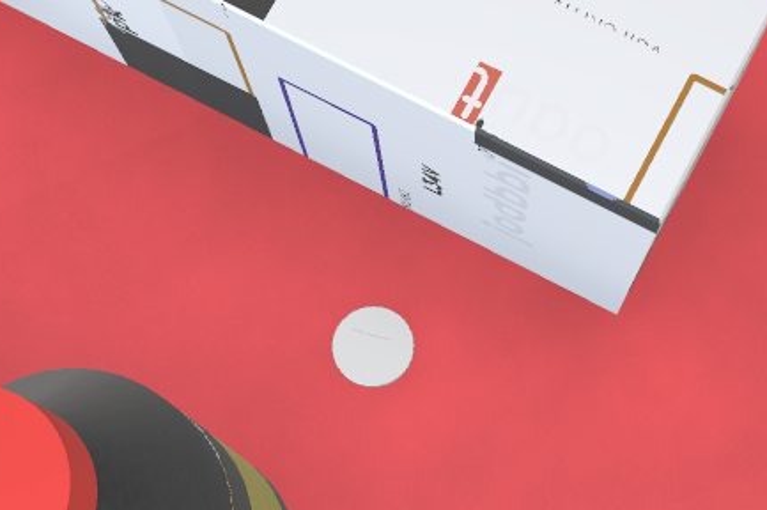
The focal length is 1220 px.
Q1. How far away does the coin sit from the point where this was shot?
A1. 12.8 inches.

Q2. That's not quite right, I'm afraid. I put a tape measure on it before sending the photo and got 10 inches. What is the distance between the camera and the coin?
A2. 10 inches.

